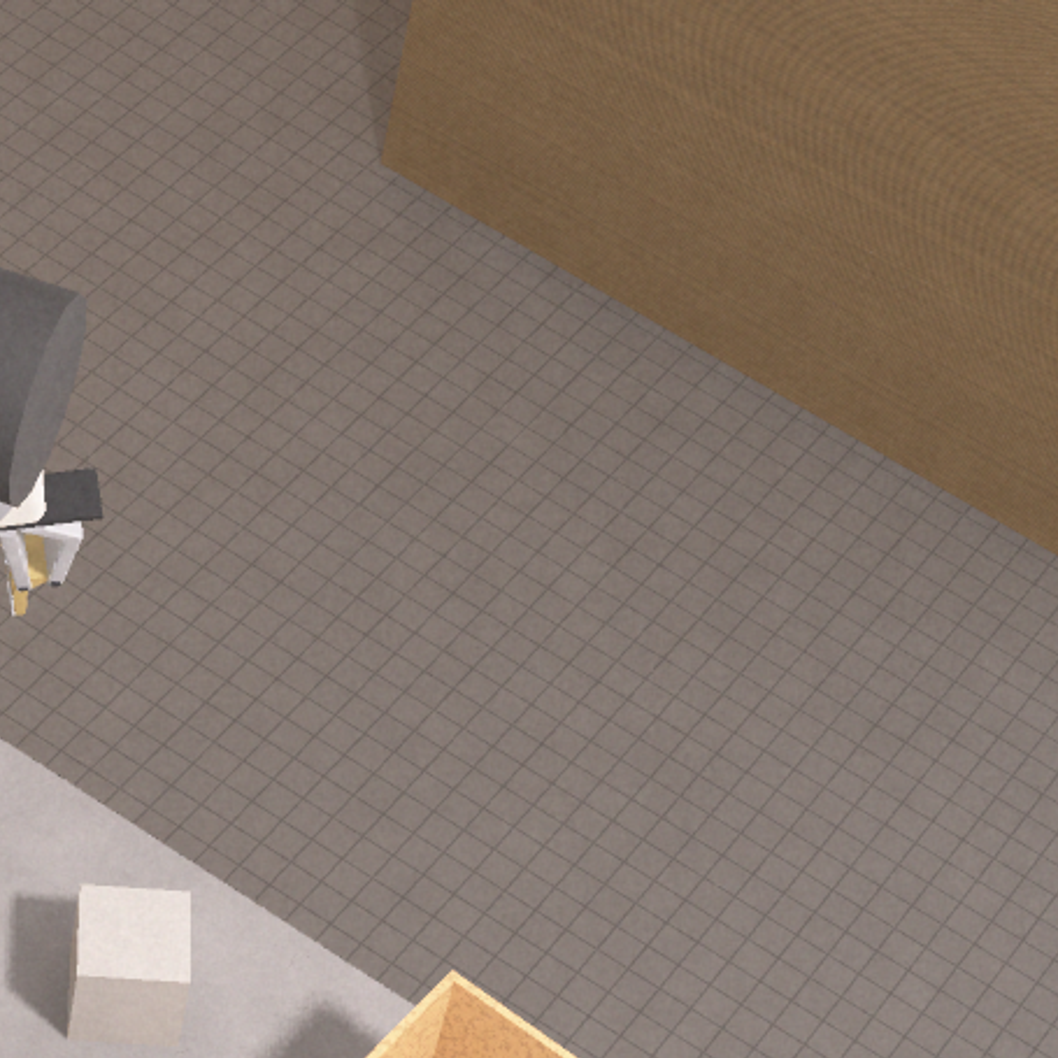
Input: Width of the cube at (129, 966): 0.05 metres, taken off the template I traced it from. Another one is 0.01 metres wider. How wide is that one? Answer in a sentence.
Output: That would be 0.06 metres.
